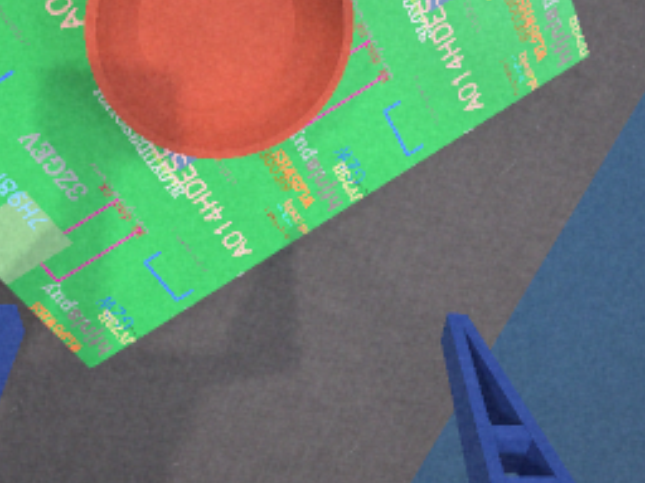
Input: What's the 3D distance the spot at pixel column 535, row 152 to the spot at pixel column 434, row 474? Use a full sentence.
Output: Measured in 3D, the distance from the spot at pixel column 535, row 152 to the spot at pixel column 434, row 474 is 168 cm.
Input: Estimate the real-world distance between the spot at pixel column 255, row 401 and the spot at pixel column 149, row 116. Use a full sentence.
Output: The direct distance between the spot at pixel column 255, row 401 and the spot at pixel column 149, row 116 works out to 16 cm.
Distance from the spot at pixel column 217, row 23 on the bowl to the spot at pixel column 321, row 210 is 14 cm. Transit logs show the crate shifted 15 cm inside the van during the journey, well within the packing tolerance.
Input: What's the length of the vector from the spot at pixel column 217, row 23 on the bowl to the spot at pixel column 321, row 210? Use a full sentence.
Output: The vector from the spot at pixel column 217, row 23 on the bowl to the spot at pixel column 321, row 210 has a length of 14 cm.
